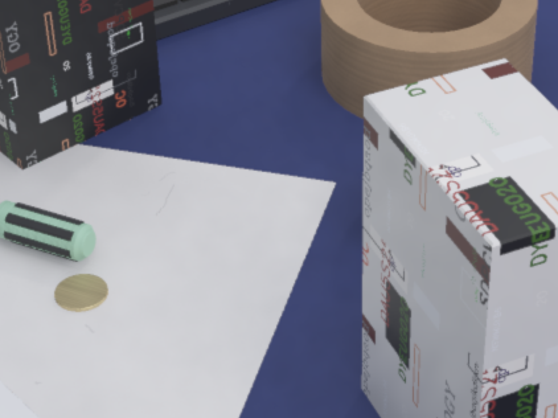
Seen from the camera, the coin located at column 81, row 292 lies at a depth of 70 centimetres.
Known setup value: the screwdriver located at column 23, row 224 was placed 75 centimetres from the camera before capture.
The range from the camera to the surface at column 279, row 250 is 76 centimetres.
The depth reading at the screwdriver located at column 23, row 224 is 75 centimetres.
